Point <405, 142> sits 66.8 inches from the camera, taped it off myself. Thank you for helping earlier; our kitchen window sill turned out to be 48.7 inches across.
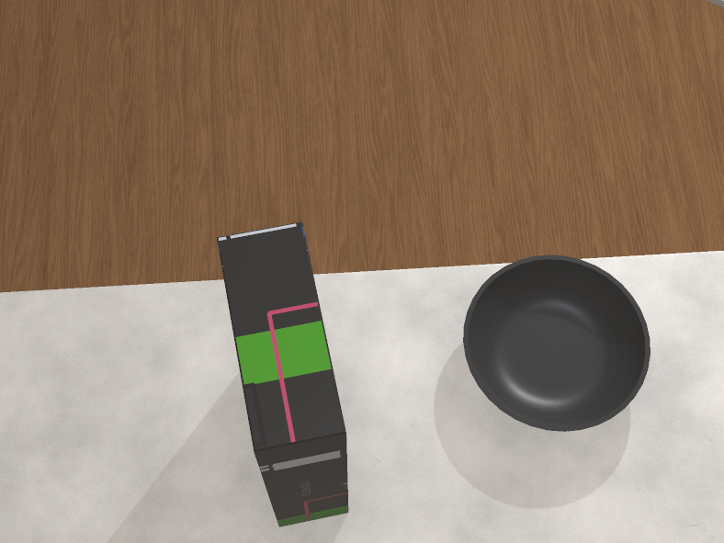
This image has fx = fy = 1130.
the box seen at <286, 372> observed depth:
19.6 inches.
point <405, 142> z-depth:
66.8 inches.
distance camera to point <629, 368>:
26.4 inches.
